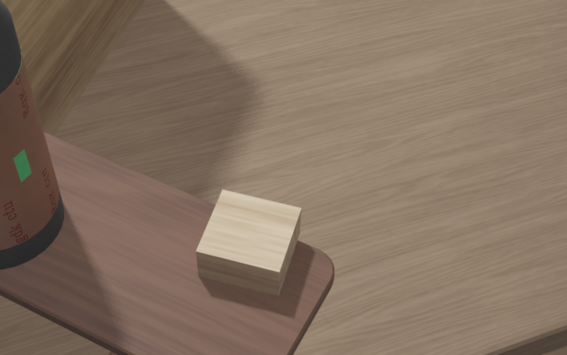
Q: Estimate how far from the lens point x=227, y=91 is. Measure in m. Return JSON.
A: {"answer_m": 0.691}
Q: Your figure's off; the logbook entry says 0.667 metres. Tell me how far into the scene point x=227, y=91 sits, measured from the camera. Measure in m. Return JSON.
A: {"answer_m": 0.667}
